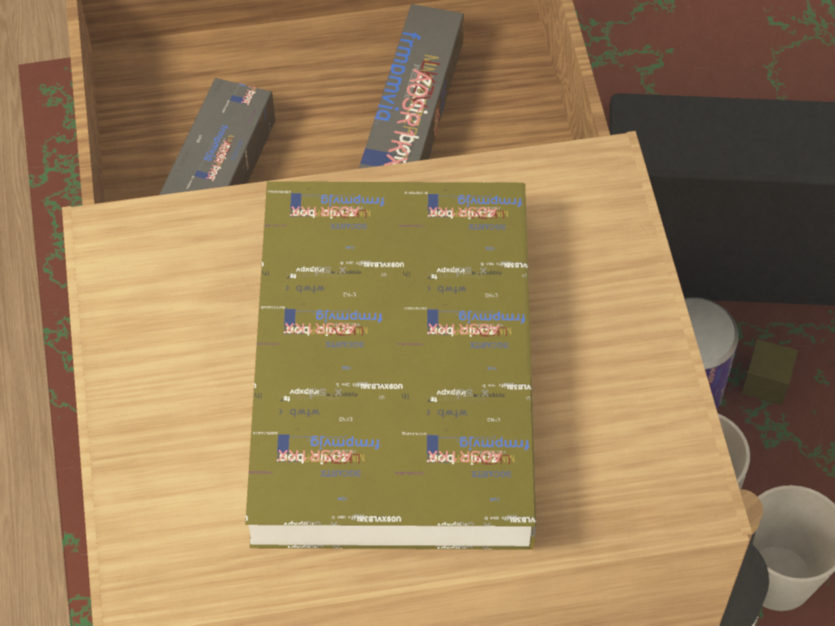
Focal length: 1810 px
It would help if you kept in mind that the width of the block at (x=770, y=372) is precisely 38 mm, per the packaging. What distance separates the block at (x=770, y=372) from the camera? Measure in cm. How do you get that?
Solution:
Actual size ≈ 3.8 cm (as stated)
Opposite edges: (749, 366), (790, 377)
Size in pixels = √((790 - 749)² + (377 - 366)²) = 42 px
Distance = focal length · actual size / size in pixels = 1810 · 3.8 / 42 = 163.8 cm
